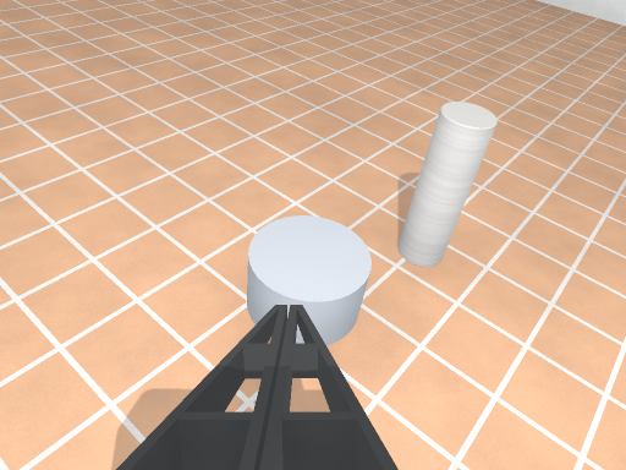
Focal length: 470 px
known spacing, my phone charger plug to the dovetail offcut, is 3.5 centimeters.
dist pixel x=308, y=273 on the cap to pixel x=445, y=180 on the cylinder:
8 centimeters.
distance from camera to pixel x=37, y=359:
19.2 centimeters.
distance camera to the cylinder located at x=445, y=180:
22.3 centimeters.
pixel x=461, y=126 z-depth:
20.5 centimeters.
